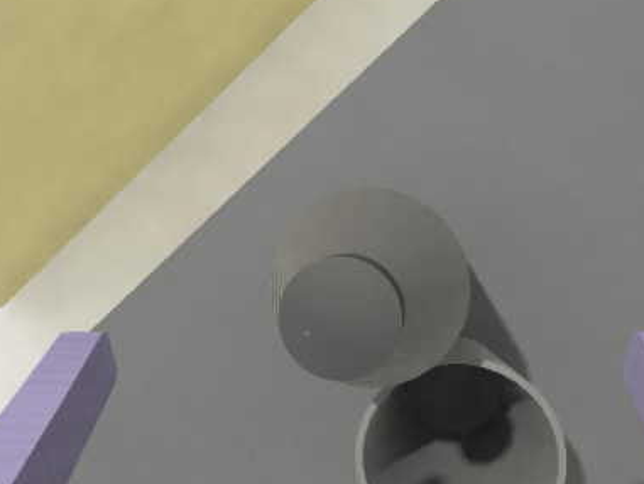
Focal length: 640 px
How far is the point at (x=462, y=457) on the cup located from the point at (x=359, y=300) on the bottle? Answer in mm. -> ~216 mm
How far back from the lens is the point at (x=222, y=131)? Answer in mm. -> ~1191 mm
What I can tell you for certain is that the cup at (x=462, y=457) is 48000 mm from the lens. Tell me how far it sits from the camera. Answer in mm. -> It looks closer to 331 mm, so I'd double-check that 48000 mm.
